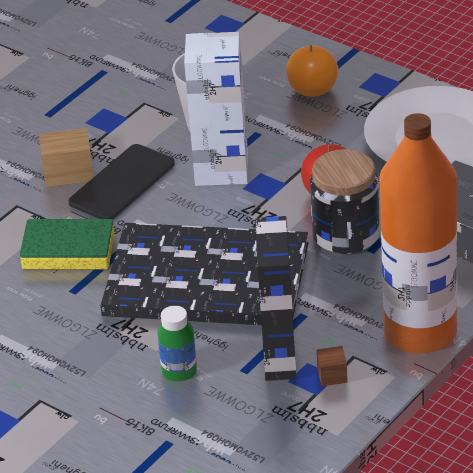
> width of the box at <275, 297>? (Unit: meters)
Approx. 0.04 m
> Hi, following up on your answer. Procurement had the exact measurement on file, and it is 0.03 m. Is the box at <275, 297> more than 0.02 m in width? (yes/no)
Yes
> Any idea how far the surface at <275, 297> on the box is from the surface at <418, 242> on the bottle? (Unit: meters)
Approx. 0.15 m
